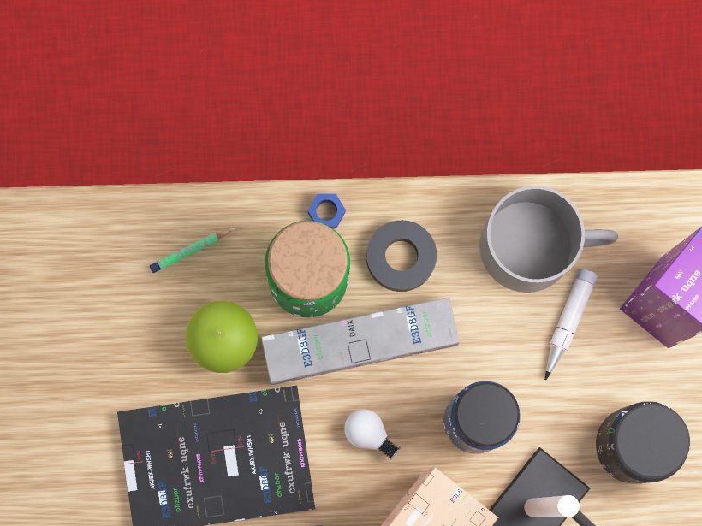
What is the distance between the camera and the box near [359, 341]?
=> About 1.86 m.
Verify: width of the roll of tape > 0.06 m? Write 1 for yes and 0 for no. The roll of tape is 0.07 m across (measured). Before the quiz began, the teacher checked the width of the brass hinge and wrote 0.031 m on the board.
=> 1
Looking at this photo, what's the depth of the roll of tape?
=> That's 1.97 m.
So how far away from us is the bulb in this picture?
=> The camera is 1.93 m from the bulb.
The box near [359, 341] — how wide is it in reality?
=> 0.05 m
